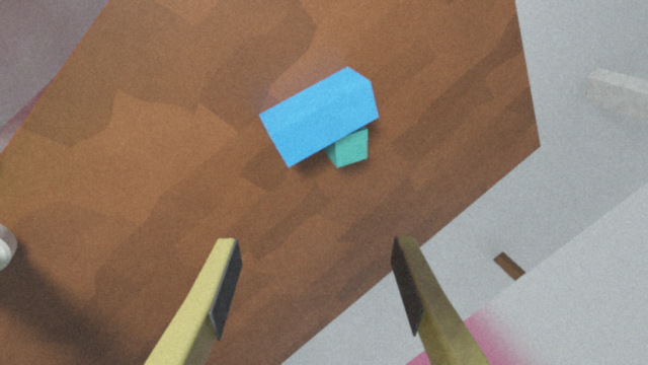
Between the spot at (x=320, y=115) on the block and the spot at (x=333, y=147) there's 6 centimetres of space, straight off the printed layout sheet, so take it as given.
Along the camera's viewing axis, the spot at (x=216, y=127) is 31 centimetres out.
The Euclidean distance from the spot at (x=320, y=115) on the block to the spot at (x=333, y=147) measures 6 centimetres.
